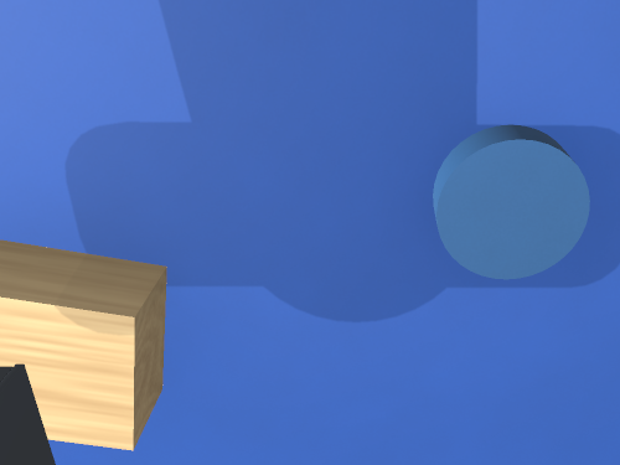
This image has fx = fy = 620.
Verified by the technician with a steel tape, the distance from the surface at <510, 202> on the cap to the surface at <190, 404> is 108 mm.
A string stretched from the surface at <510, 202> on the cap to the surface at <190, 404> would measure 108 mm.
